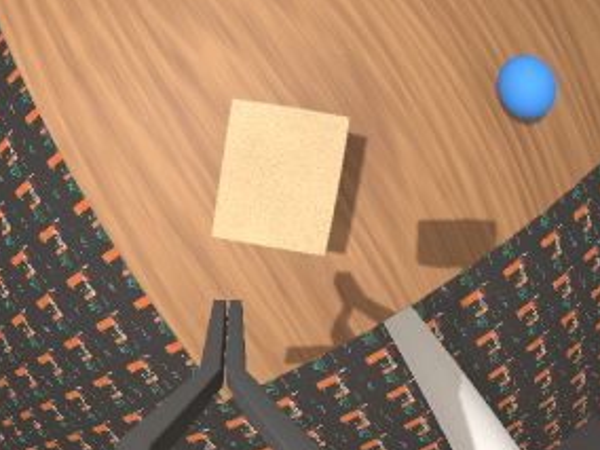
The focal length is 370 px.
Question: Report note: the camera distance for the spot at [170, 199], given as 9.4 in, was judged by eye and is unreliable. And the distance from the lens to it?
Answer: 12.9 in.

